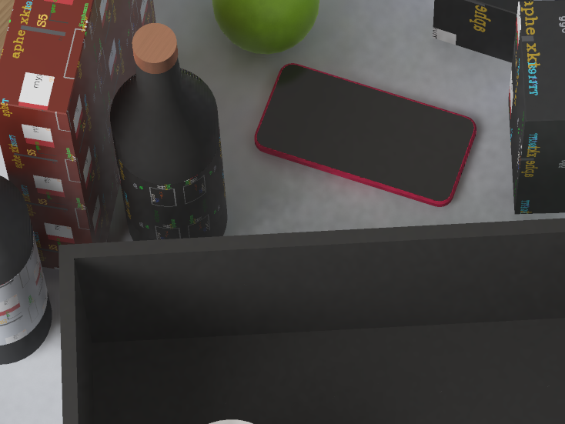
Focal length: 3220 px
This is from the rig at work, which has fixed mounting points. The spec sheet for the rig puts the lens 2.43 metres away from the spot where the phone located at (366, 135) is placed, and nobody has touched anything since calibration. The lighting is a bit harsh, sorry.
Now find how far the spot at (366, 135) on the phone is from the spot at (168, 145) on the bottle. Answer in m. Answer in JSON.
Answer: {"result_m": 0.25}
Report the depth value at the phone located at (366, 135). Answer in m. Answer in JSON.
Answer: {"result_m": 2.43}
